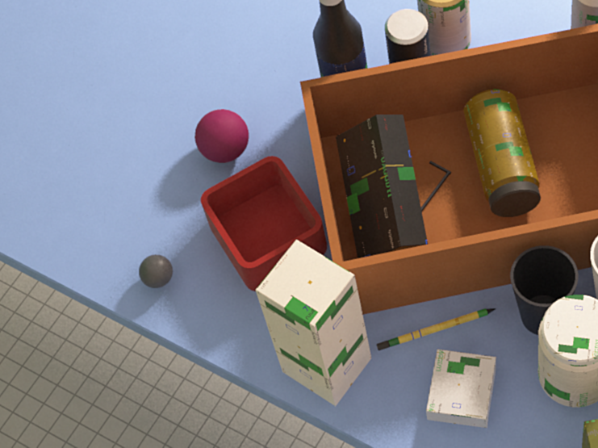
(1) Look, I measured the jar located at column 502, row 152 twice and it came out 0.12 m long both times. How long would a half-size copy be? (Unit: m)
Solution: 0.06 m
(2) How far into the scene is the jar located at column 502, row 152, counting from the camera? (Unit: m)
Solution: about 1.39 m
